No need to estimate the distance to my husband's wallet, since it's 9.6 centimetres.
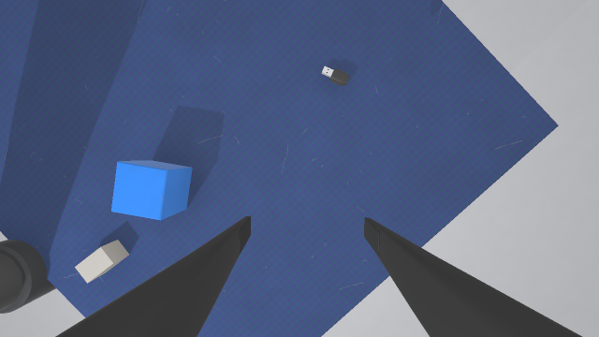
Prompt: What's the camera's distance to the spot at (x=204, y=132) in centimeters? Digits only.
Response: 28.8

